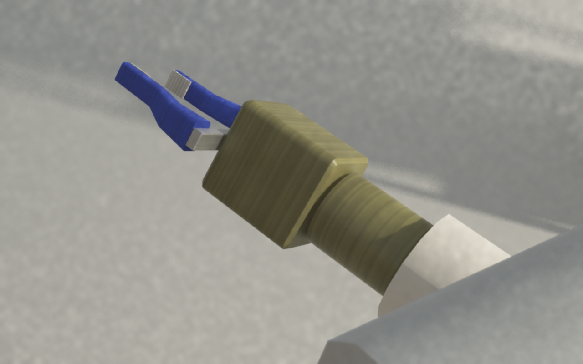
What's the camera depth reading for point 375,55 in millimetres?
It's roughly 1019 mm from the lens.
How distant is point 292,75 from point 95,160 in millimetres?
Around 264 mm.
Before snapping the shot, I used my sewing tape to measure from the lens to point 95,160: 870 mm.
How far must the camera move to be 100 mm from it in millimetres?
Going by the figure you gave, it's 770 mm.
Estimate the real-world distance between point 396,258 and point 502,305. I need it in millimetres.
I get 188 mm.
